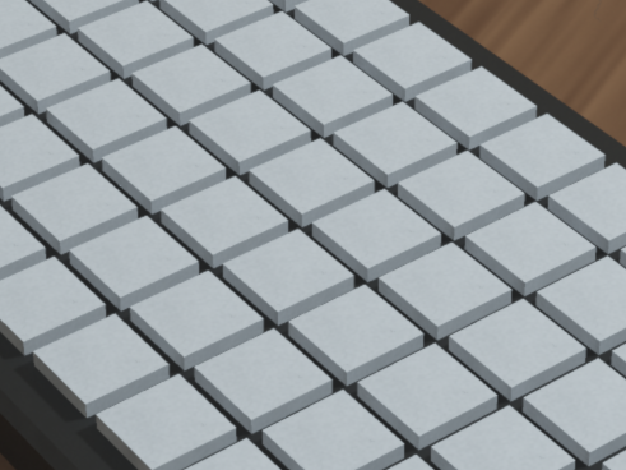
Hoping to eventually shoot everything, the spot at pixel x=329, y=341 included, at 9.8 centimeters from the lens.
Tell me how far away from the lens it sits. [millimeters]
Approx. 427 mm
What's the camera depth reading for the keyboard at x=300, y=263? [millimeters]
Approx. 443 mm
